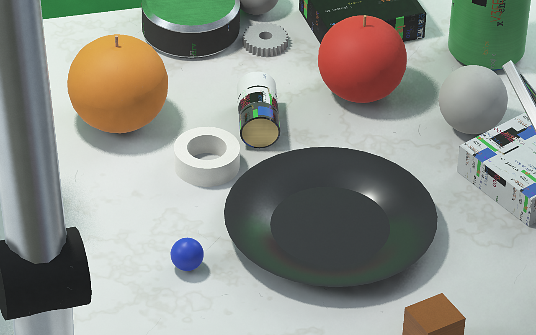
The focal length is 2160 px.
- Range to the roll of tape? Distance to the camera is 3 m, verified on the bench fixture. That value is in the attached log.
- 3 m.
